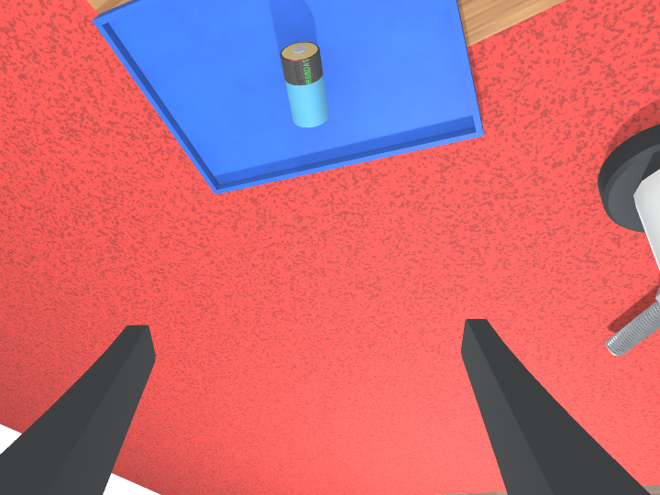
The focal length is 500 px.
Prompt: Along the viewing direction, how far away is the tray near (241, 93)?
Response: 14.4 in

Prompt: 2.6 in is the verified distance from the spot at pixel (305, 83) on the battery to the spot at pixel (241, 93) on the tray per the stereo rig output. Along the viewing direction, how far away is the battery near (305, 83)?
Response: 12.9 in

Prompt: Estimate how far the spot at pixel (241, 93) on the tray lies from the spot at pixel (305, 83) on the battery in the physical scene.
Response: 2.6 in

